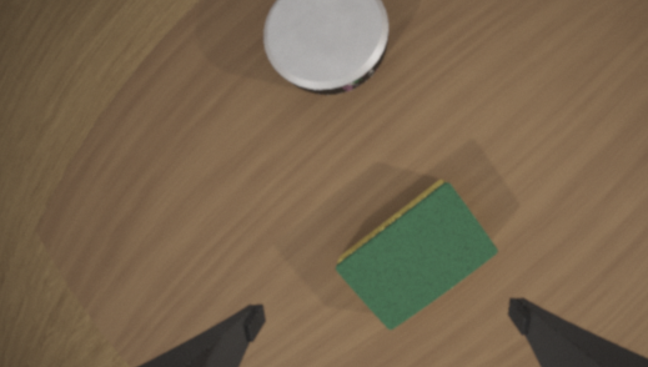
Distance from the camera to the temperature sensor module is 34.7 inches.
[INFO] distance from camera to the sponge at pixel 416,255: 9 inches
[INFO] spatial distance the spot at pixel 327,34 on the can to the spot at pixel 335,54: 0.6 inches
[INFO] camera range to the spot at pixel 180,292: 11.5 inches
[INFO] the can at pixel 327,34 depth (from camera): 8.5 inches
